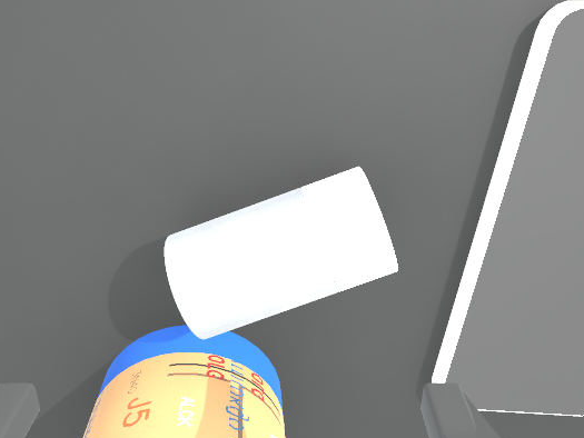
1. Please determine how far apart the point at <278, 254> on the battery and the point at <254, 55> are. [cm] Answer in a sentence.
Measured in 3D, the distance from the point at <278, 254> on the battery to the point at <254, 55> is 5.8 centimeters.
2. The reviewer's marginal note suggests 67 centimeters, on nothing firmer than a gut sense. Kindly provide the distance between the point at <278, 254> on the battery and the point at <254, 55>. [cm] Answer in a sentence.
The segment joining the point at <278, 254> on the battery and the point at <254, 55> has a length of 5.8 centimeters.
